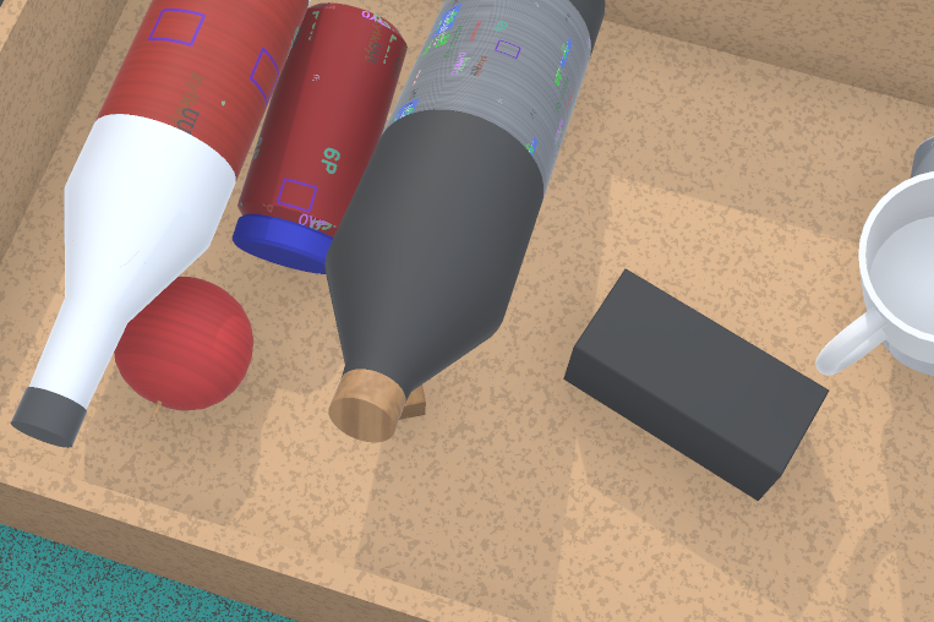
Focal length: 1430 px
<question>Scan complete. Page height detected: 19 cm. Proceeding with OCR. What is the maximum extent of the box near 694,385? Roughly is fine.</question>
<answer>12 cm or so.</answer>
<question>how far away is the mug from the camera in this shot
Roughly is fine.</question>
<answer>72 cm.</answer>
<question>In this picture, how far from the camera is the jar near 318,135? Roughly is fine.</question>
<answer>The camera is 75 cm from the jar near 318,135.</answer>
